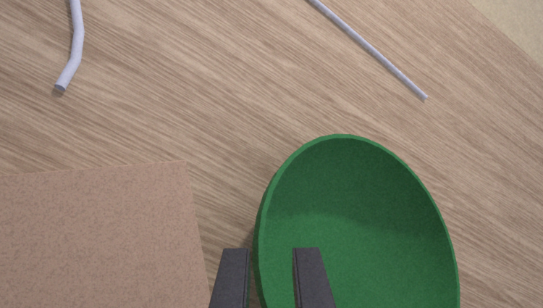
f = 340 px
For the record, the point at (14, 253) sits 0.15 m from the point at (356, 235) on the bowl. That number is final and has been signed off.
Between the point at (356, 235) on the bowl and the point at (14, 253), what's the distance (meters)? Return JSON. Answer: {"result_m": 0.15}
